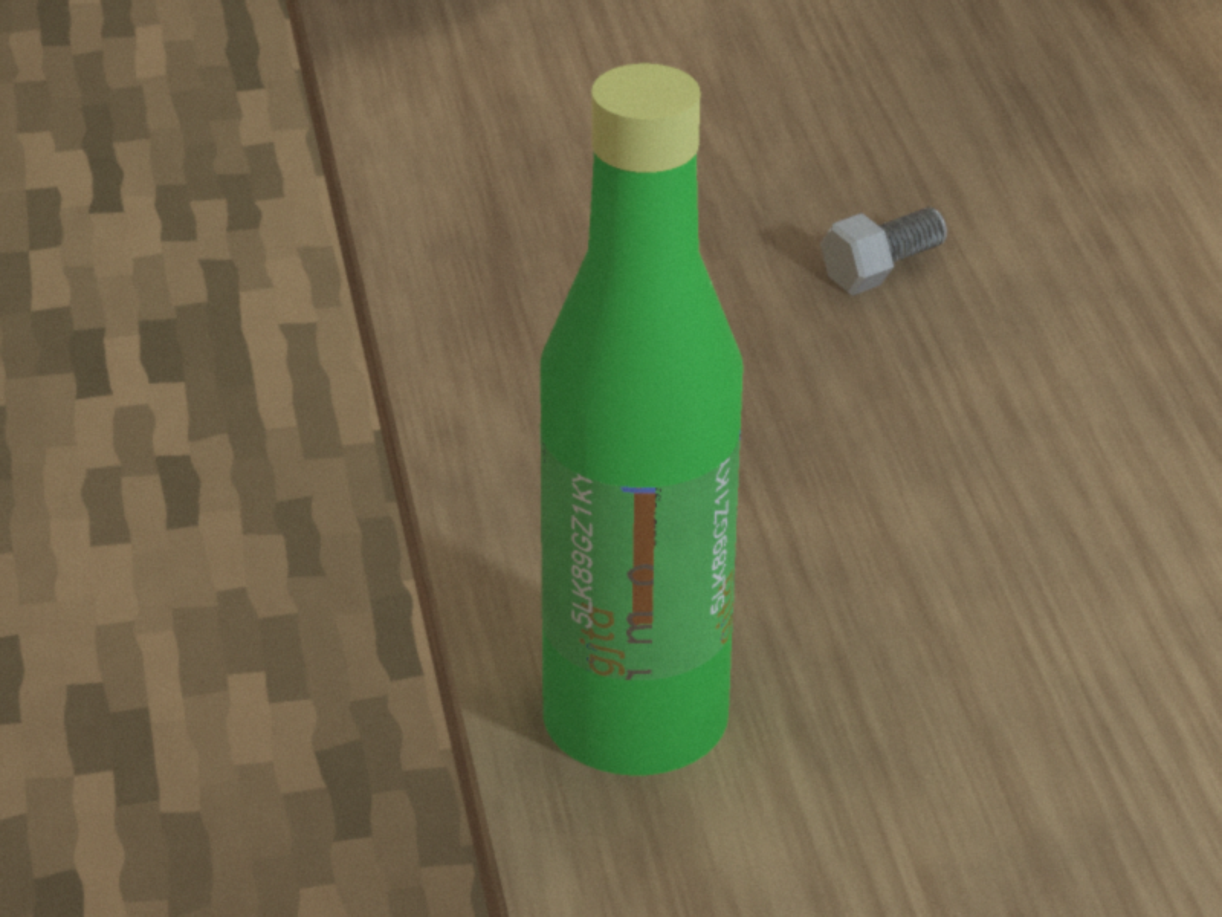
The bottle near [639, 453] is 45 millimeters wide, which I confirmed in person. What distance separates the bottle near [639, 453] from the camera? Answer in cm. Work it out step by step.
Physical size = 4.5 cm (as stated)
Edges: (541, 420), (740, 420)
Apparent size = 740 - 541 = 199 px
Focal length ~ 3100 px
Depth = focal length * physical size / apparent size = 3100 * 4.5 / 199 = 70.1 cm
